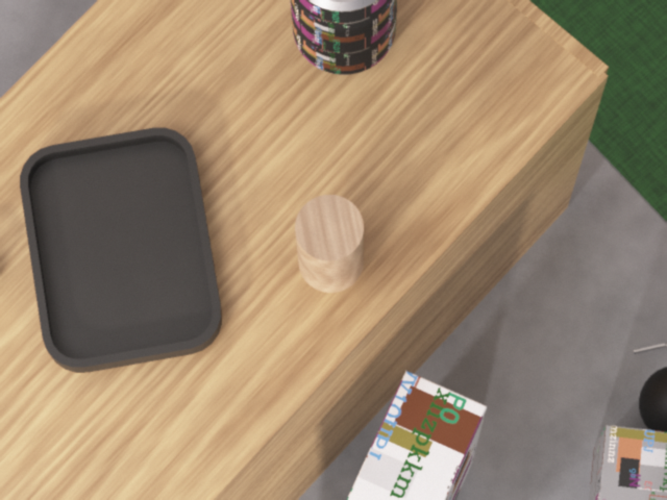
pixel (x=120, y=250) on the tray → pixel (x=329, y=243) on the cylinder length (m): 0.15
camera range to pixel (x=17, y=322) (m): 1.46
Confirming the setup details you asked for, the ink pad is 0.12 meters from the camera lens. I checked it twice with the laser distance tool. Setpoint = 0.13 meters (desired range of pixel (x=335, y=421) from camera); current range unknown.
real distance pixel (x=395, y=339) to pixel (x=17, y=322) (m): 0.26
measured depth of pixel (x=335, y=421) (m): 1.6
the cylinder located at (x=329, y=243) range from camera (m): 1.39
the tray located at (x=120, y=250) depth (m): 1.46
